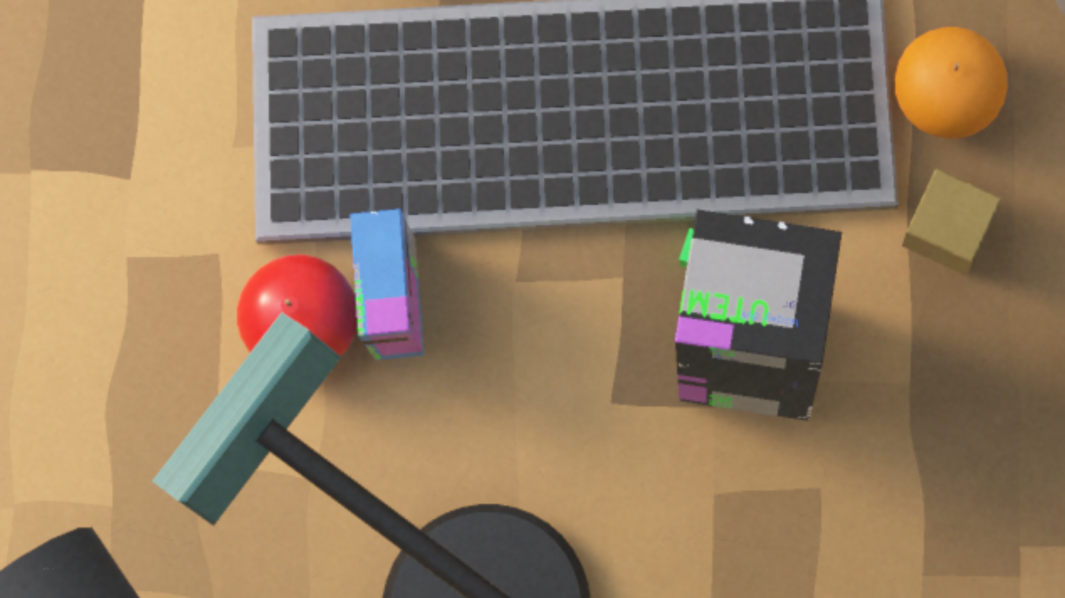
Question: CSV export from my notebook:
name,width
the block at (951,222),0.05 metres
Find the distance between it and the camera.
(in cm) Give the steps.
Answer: True size ~ 5.0 cm (given)
Endpoints: (917, 206), (983, 237)
Size in pixels = sqrt((983 - 917)**2 + (237 - 206)**2) = 73 px
Focal length ~ 2820 px
Depth = focal length * true size / size in pixels = 2820 * 5.0 / 73 = 193.2 cm
